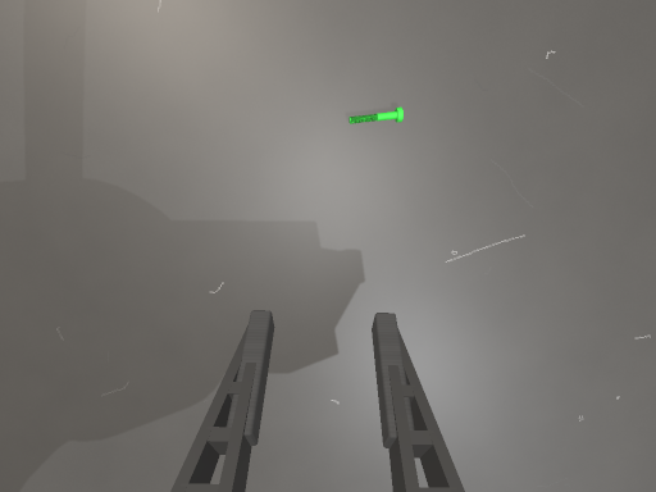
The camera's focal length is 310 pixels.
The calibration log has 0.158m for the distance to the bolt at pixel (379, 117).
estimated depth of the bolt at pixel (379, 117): 0.158m
